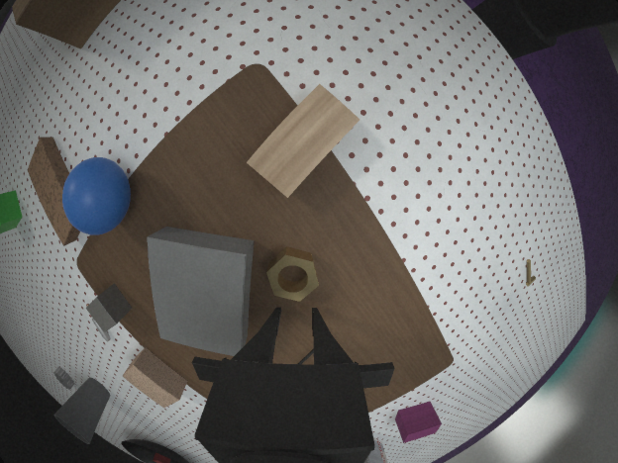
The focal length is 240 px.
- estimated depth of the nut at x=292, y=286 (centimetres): 17.1
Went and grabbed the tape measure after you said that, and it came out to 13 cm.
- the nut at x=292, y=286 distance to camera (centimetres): 13
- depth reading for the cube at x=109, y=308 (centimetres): 11.6
